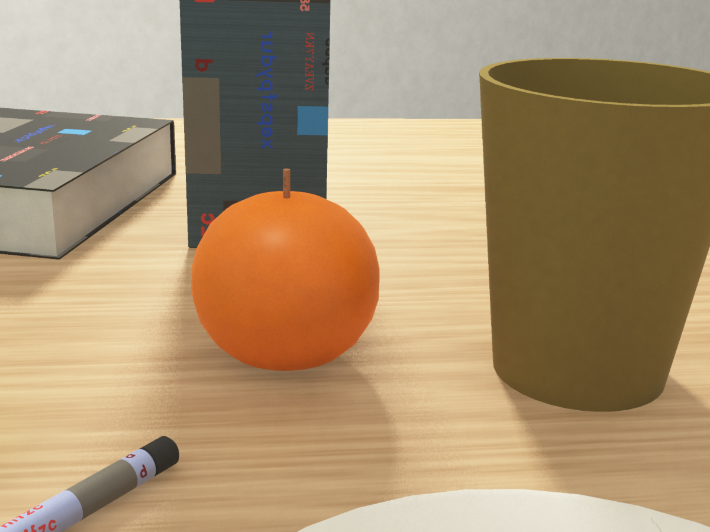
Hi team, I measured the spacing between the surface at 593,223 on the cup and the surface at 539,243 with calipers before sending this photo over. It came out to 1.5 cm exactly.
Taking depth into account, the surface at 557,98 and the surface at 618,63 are 6.6 cm apart.
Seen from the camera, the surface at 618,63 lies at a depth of 27.1 cm.
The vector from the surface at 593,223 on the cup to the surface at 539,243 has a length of 1.5 cm.
